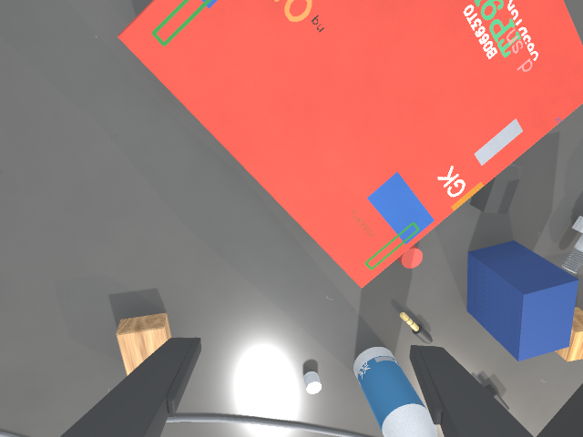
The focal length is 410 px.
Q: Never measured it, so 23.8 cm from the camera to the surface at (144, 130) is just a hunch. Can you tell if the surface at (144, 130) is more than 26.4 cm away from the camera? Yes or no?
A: yes
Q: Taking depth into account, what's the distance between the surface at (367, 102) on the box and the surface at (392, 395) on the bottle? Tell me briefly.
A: Around 28.1 cm, point to point.
